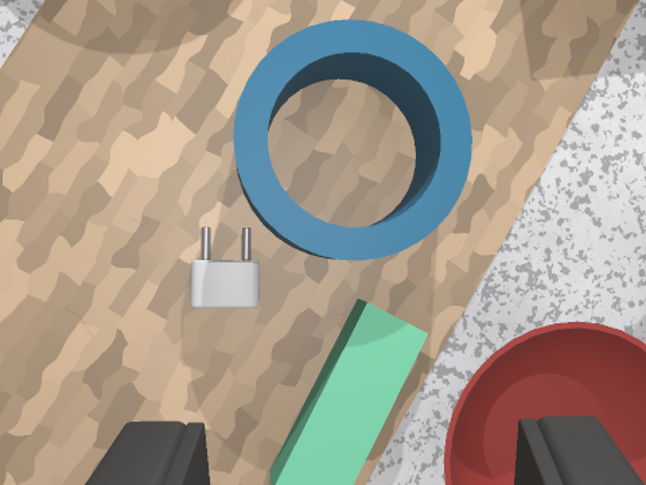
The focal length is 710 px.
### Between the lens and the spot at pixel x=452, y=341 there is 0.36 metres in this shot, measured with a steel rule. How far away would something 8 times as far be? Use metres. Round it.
2.88 metres.

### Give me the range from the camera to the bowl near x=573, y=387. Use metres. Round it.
0.36 metres.

